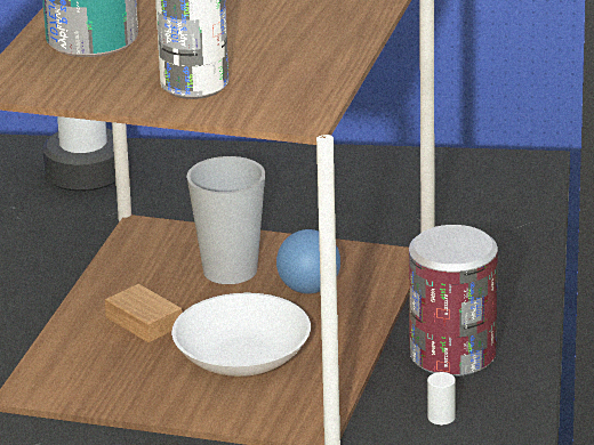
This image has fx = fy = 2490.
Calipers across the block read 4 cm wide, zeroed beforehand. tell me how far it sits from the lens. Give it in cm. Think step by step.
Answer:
Real size = 4.0 cm (given)
Edge pixels: (129, 331), (151, 292)
Size in the image = sqrt((151 - 129)^2 + (331 - 292)^2) = 45 px
Depth = focal length * real size / size in the image = 2490 * 4.0 / 45 = 221.3 cm
